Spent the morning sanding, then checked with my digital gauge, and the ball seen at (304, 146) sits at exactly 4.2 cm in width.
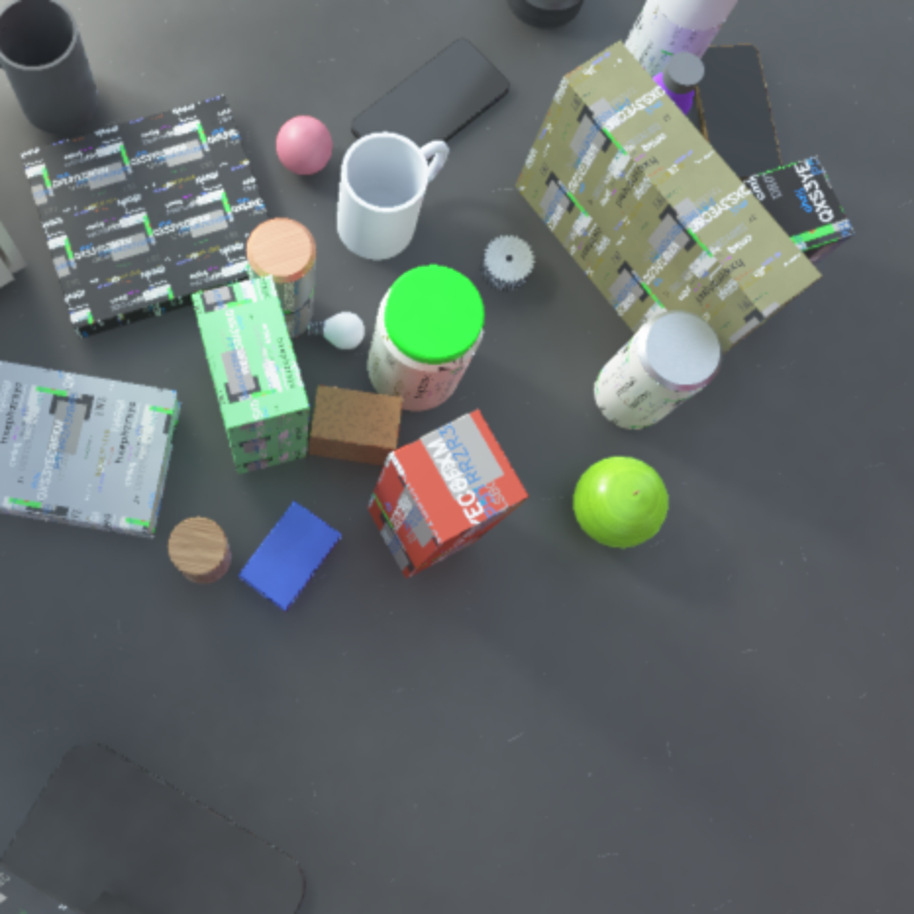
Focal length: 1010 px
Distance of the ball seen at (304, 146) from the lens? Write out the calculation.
True size = 4.2 cm (your figure)
Edge pixels: (277, 145), (330, 145)
Size in pixels = 330 - 277 = 53 px
Depth = focal length * true size / size in pixels = 1010 * 4.2 / 53 = 80.0 cm
